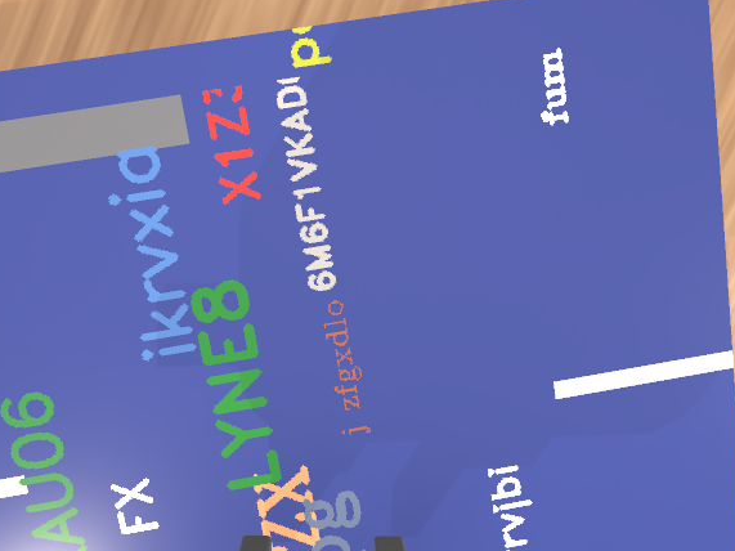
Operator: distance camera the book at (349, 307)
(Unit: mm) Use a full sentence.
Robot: Measured from the camera, the book at (349, 307) is 131 mm away.
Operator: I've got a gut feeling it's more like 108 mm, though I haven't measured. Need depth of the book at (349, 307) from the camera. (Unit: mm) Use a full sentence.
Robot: The range from the camera to the book at (349, 307) is 131 mm.
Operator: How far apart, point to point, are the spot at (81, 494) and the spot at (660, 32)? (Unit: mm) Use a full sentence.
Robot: The distance from the spot at (81, 494) to the spot at (660, 32) is 149 mm.
